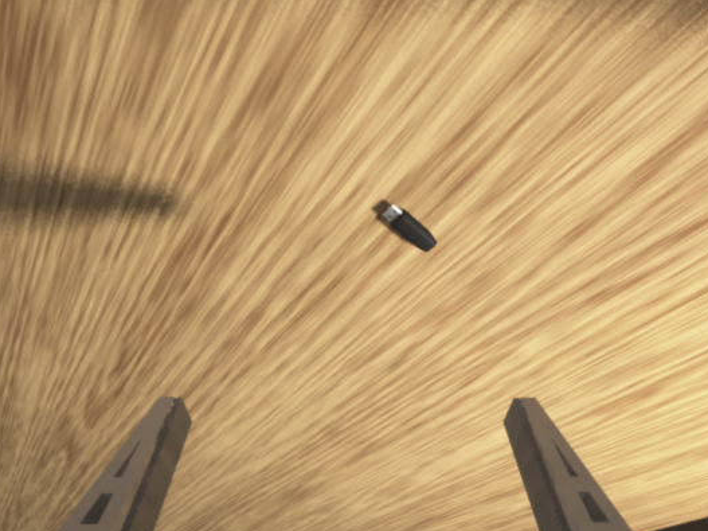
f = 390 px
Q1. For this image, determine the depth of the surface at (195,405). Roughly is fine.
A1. About 32 centimeters.

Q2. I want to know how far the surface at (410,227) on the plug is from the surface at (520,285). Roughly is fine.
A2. About 8 centimeters.

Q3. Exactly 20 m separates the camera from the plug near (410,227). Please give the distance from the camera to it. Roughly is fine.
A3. 20 m can't be right. It looks like about 20 centimeters.

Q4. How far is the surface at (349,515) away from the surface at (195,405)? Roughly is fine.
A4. About 28 centimeters.

